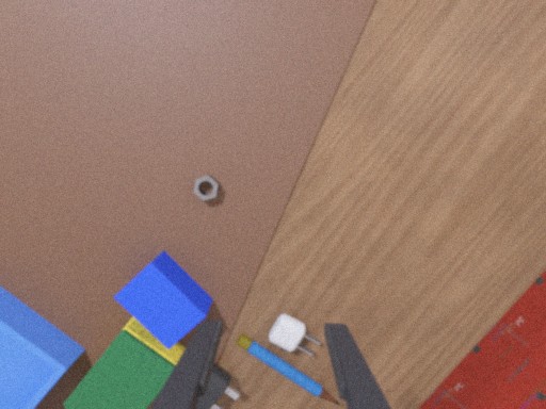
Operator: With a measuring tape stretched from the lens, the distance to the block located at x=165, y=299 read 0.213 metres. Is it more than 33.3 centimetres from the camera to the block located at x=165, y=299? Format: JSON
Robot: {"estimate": false}
